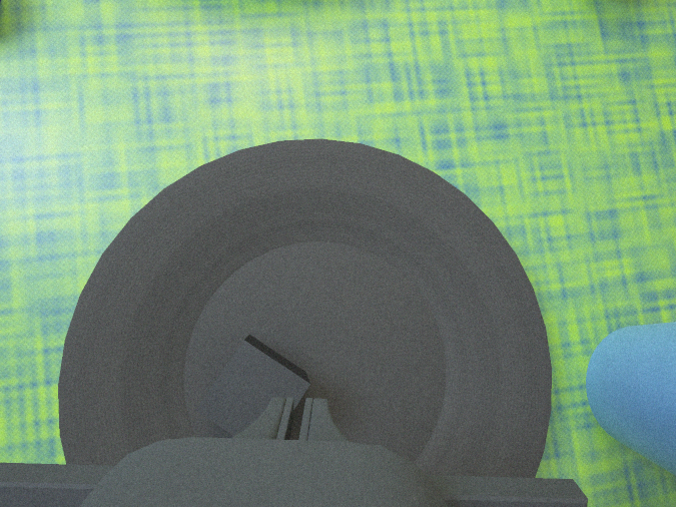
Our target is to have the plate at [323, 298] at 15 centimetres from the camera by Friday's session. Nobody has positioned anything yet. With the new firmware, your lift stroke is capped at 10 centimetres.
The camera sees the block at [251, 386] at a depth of 16.7 centimetres.
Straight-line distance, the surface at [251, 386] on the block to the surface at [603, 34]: 25.4 centimetres.
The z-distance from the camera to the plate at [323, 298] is 20.4 centimetres.
